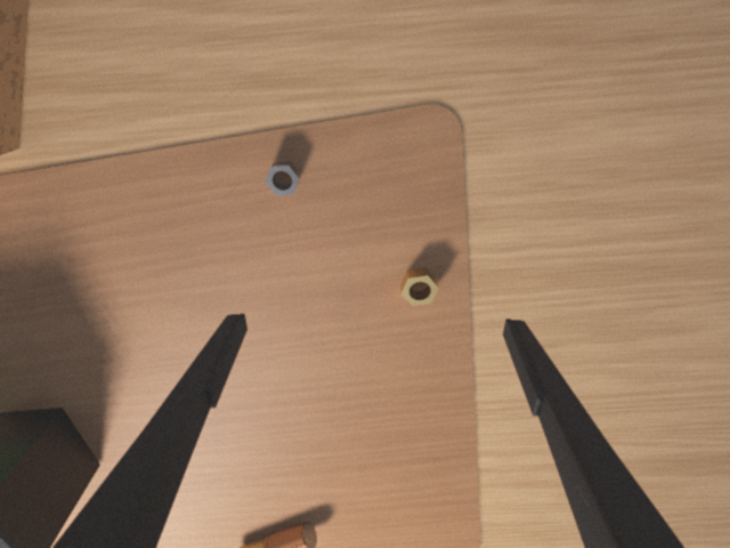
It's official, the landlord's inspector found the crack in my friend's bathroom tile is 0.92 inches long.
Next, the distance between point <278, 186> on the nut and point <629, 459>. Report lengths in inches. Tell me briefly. It comes to 11.1 inches.
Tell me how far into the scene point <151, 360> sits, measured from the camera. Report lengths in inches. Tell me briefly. 9.6 inches, roughly.
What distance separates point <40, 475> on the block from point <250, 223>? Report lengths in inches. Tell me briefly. Approximately 7.5 inches.
